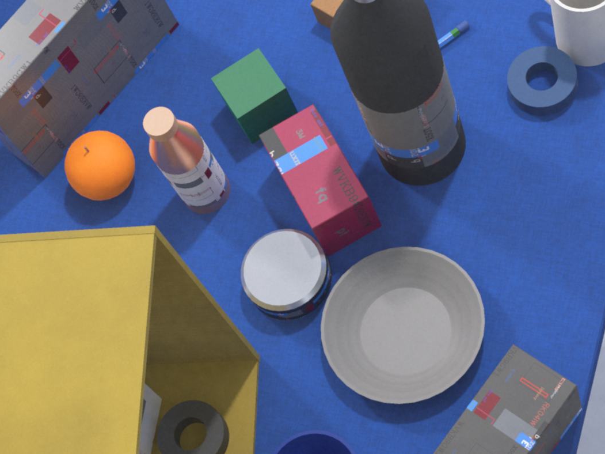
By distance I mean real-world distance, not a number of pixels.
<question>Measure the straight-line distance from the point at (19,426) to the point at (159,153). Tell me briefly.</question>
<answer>Estimated: 0.375 m.</answer>
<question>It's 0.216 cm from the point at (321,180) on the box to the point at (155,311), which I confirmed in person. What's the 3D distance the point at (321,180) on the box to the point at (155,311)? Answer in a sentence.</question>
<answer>I think there's been a mix-up: it looks like 0.216 m, not 0.216 cm.</answer>
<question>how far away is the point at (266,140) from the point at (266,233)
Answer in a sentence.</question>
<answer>It's about 0.099 m.</answer>
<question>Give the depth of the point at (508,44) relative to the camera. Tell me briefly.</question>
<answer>1.504 m or so.</answer>
